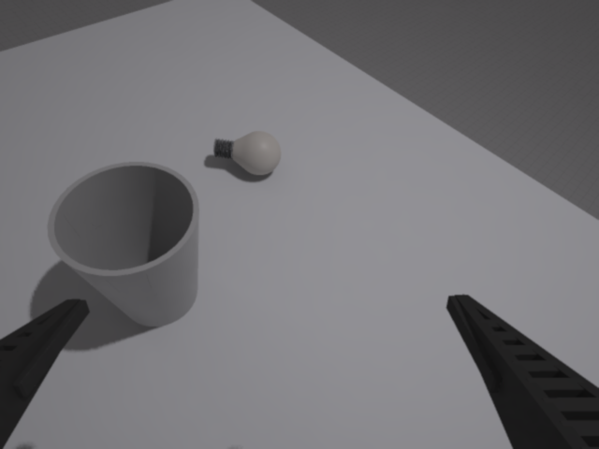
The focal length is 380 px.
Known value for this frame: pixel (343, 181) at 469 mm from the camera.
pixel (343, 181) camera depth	469 mm
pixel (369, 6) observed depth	2612 mm
